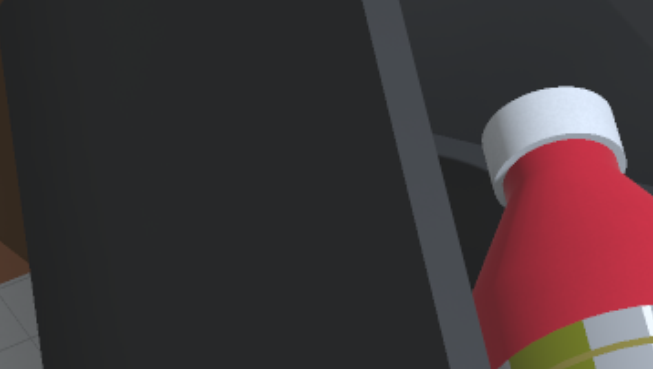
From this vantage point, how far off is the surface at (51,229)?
About 56.1 centimeters.
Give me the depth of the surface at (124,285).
About 52.8 centimeters.
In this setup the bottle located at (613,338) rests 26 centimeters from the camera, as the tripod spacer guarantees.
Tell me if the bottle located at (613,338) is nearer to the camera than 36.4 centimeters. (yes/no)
Yes.
